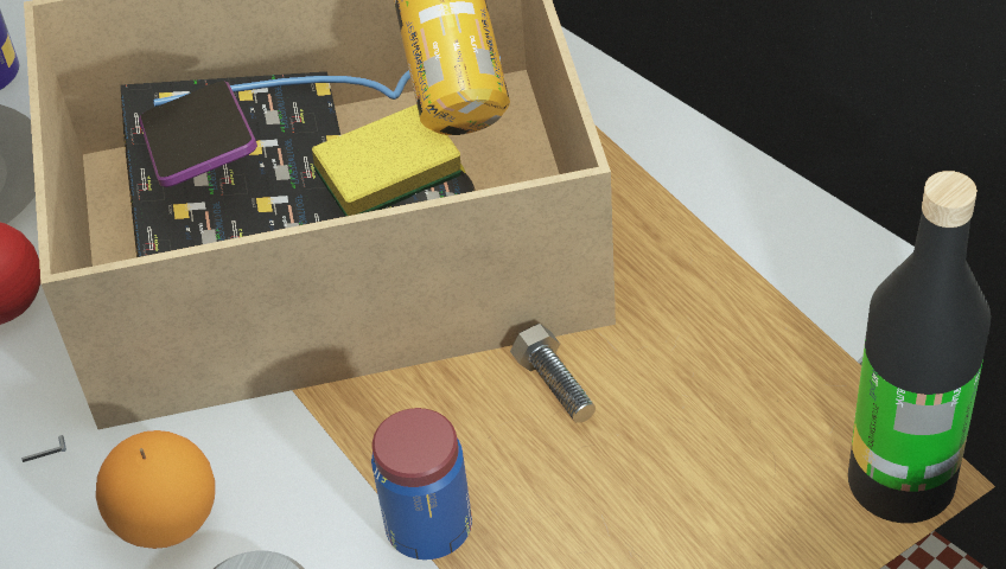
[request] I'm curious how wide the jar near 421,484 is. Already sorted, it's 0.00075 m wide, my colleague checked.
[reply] Roughly 0.06 m. The 0.00075 m figure must have the wrong number or unit.
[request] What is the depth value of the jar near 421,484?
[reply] 1.25 m.
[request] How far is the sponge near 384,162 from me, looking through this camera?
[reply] 1.41 m.
